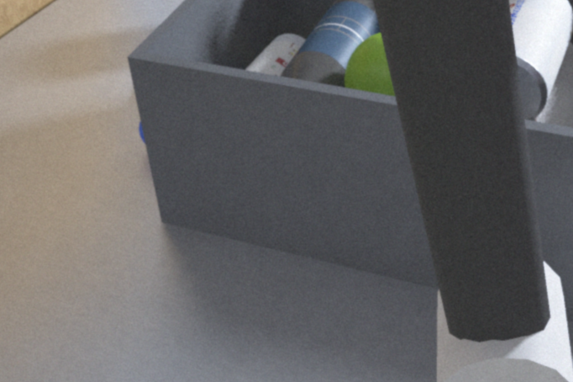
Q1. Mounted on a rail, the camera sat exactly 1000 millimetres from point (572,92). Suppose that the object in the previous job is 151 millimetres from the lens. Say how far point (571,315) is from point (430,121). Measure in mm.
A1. 470 millimetres

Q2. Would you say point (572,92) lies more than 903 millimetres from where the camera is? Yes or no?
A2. yes

